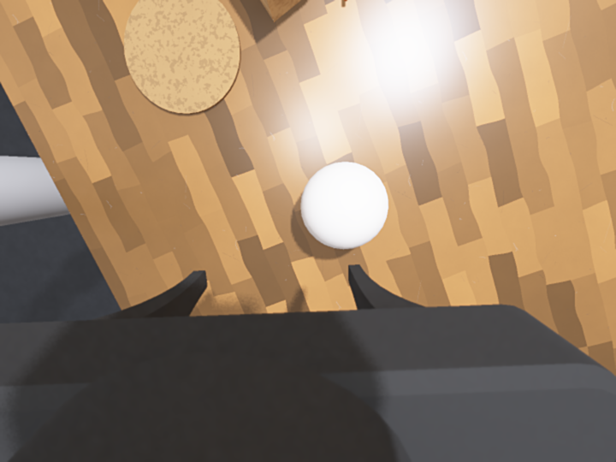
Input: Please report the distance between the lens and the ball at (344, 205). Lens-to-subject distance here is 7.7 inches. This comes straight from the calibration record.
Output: 7.7 inches
